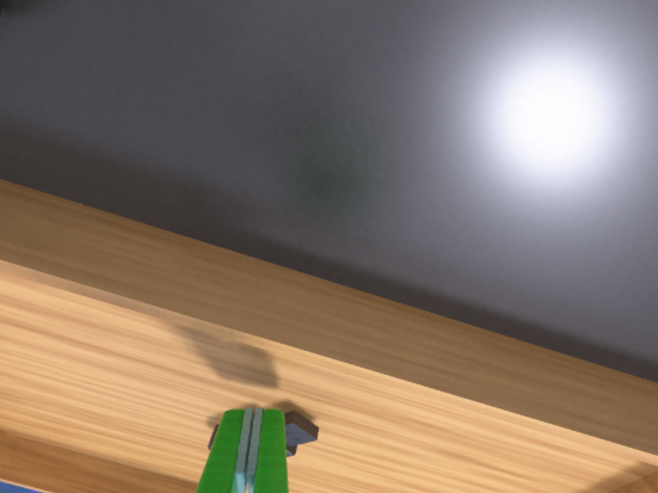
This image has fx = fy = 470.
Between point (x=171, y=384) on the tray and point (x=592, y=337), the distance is 12.1 cm.
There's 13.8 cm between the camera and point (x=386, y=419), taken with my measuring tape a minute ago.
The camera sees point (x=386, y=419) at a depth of 13.8 cm.
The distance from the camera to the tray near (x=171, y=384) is 14.3 cm.
